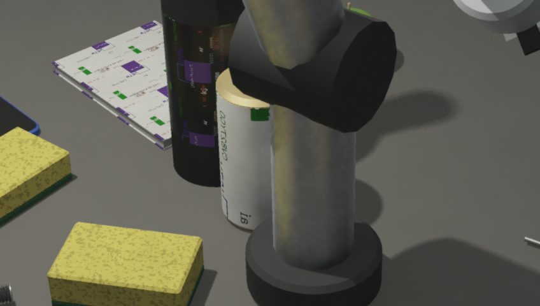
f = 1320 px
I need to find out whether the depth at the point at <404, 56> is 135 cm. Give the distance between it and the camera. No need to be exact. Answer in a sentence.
The depth is 125 cm.
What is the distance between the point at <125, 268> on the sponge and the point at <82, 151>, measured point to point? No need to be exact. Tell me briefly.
~21 cm
